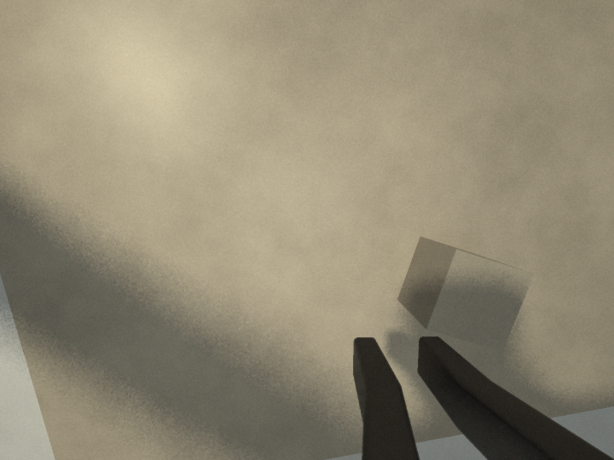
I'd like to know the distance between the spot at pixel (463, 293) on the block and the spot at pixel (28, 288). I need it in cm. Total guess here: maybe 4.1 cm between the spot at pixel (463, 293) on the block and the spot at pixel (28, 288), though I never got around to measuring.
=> 20.3 cm
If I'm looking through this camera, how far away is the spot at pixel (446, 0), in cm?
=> 14.7 cm
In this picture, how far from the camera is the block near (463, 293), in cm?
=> 12.9 cm
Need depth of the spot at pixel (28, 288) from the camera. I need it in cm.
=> 15.4 cm
